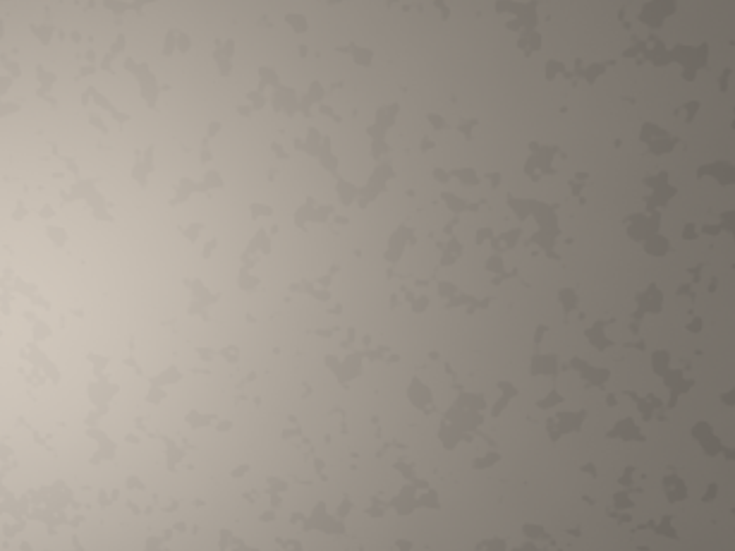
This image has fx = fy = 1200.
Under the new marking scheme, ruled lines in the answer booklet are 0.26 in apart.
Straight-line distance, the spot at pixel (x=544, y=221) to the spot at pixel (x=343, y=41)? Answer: 3 in
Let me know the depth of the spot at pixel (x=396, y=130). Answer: 13.8 in
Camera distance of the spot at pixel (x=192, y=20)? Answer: 13.8 in
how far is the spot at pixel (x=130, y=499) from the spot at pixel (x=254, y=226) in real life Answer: 4.1 in
